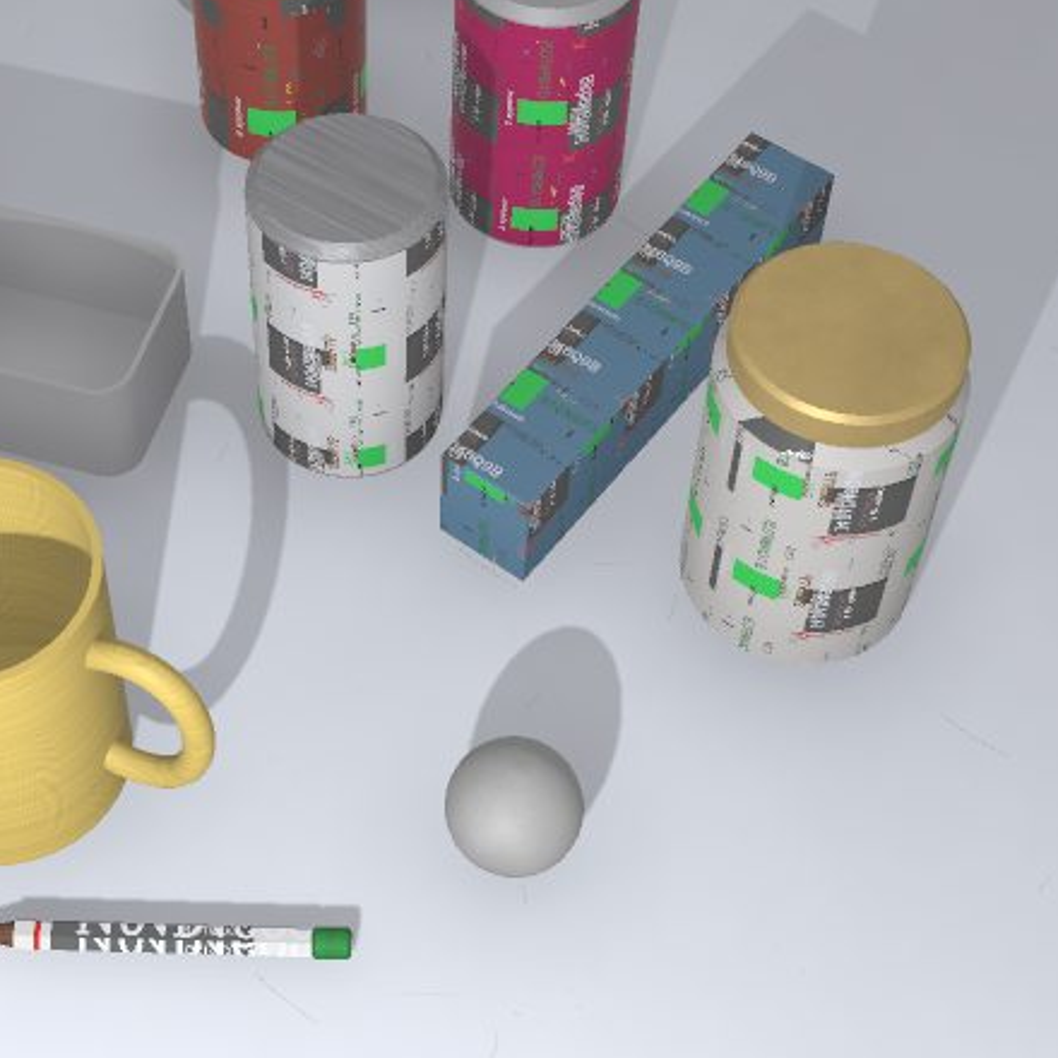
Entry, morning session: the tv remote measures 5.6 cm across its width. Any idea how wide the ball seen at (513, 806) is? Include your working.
Distance ≈ 70.9 cm
Edges: (446, 806), (583, 806)
Size in the image = 583 − 446 = 137 px
Focal length ≈ 2350 px
Physical size = distance × size in the image ÷ focal length = 70.9 × 137 ÷ 2350 = 4.1 cm
